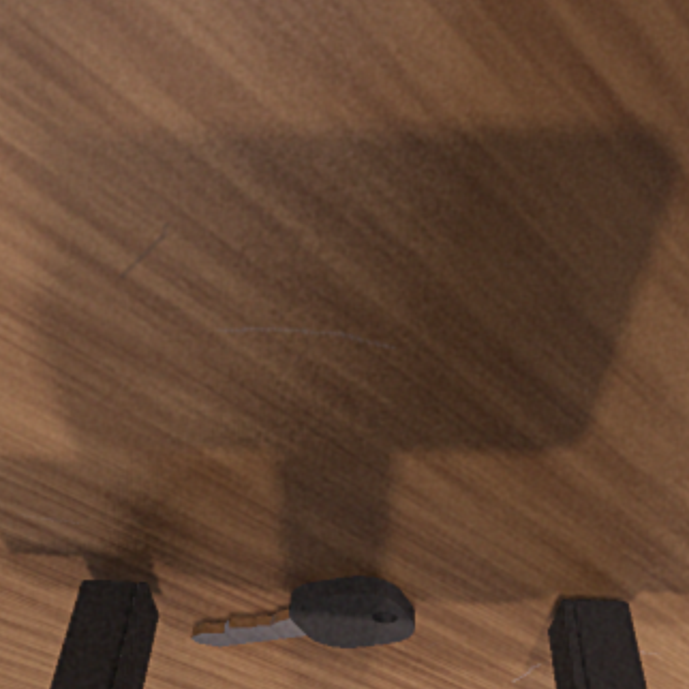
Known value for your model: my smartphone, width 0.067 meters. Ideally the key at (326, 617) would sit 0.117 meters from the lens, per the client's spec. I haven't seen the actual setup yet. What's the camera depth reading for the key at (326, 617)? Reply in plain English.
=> The depth is 0.122 meters.
